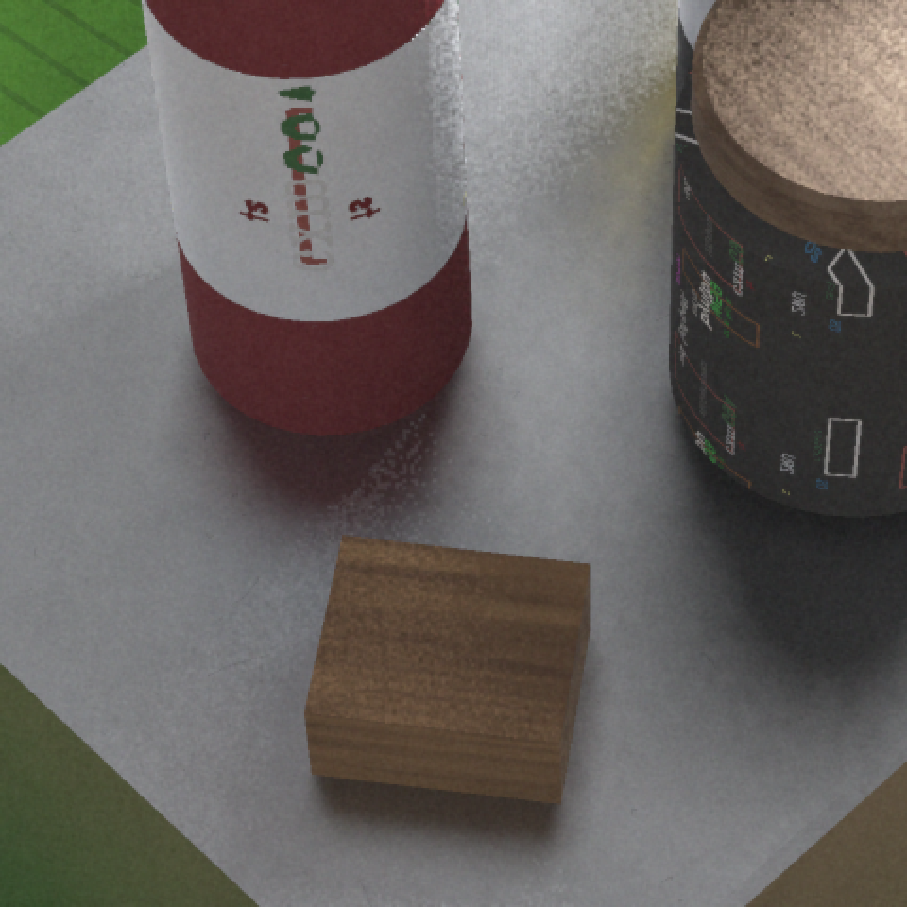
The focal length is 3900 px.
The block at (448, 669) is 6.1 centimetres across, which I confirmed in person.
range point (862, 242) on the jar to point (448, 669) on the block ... 13.9 centimetres
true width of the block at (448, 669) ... 6.1 centimetres
